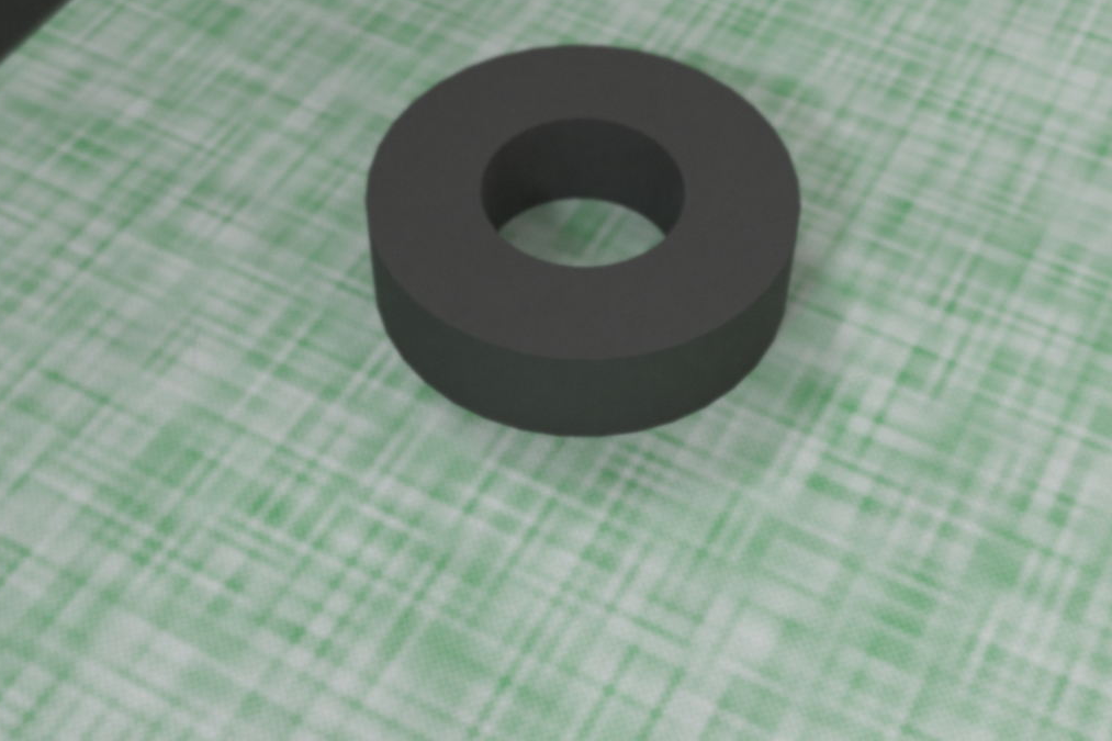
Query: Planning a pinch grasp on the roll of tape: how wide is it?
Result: 6.5 cm
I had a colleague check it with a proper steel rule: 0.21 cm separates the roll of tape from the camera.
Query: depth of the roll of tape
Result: I think there's been a mix-up: it looks like 26.6 cm, not 0.21 cm.
